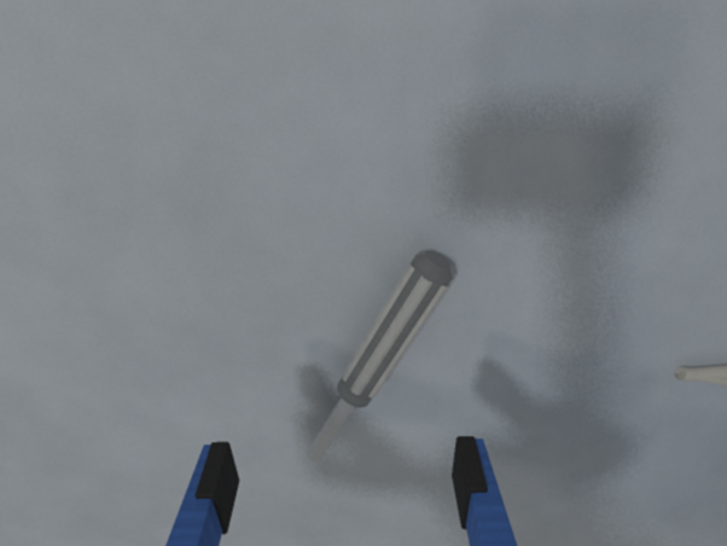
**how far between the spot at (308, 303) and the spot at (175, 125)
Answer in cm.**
It's about 8 cm.

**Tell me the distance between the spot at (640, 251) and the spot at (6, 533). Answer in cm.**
I get 35.2 cm.

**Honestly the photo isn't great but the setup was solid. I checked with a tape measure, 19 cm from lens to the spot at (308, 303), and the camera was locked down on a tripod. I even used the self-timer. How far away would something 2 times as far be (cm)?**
That comes to 38 cm.

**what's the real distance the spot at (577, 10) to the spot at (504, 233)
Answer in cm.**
Straight line: 7.4 cm.

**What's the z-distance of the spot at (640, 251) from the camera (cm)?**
18.2 cm from the camera.

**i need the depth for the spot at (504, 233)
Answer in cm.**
Depth: 17.6 cm.

